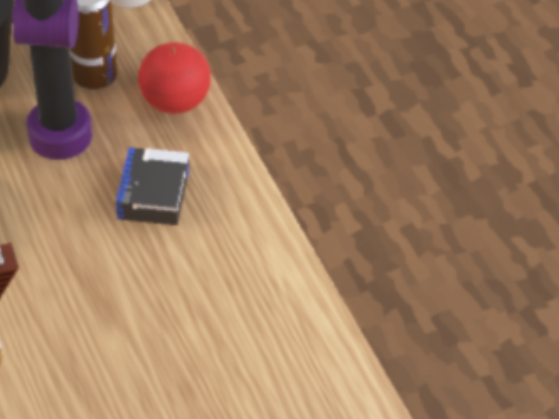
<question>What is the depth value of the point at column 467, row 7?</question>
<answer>Roughly 3.46 metres from the viewpoint.</answer>
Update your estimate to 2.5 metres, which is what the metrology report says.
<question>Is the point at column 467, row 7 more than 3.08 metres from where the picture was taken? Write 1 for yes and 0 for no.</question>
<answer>0</answer>
